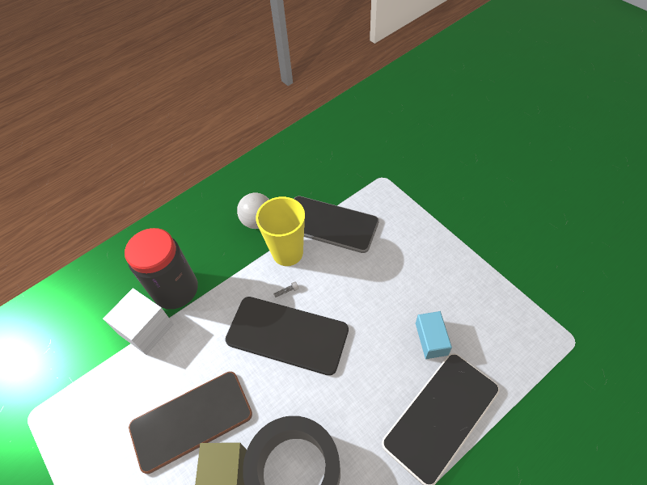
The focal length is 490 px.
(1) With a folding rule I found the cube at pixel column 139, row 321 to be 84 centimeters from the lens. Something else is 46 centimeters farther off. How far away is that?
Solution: 130 centimeters
